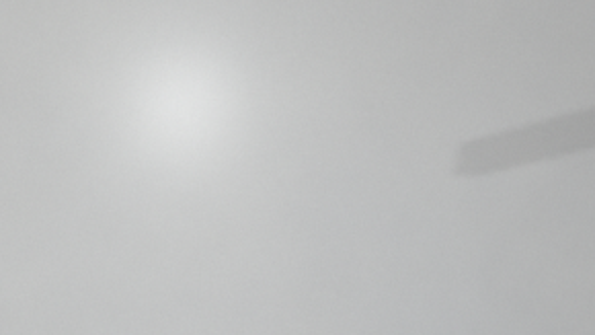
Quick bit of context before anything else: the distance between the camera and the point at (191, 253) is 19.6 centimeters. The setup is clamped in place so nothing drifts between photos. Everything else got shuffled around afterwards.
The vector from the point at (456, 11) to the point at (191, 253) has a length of 12.6 centimeters.
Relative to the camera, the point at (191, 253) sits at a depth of 19.6 centimeters.
